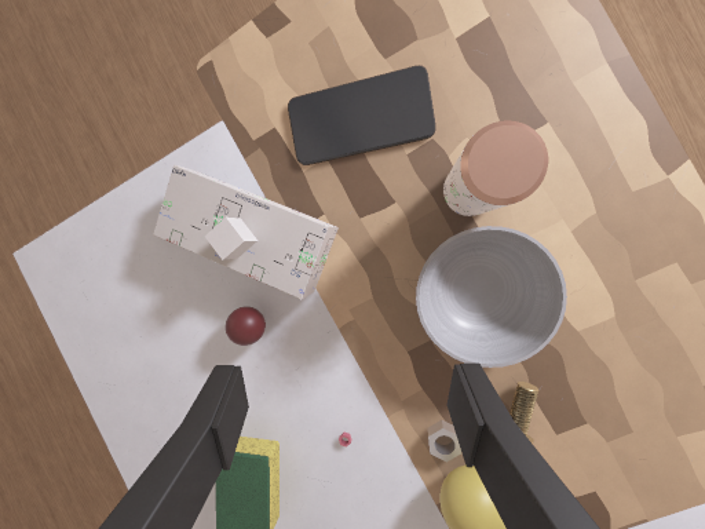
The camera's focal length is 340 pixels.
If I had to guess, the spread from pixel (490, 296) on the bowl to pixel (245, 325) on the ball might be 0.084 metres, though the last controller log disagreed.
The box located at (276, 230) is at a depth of 0.337 metres.
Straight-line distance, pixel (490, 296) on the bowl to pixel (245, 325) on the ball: 0.255 metres.
